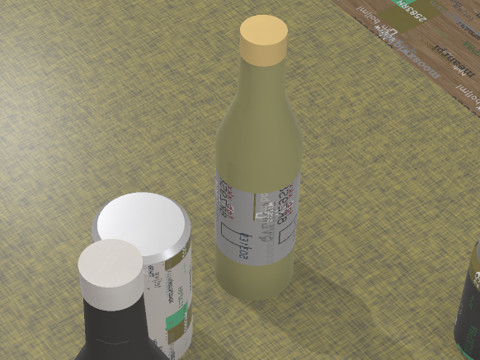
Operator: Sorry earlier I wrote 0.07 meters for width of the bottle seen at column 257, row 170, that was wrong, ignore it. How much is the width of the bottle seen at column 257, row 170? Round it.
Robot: ~0.06 meters
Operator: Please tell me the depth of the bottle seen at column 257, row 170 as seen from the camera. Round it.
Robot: ~0.87 meters
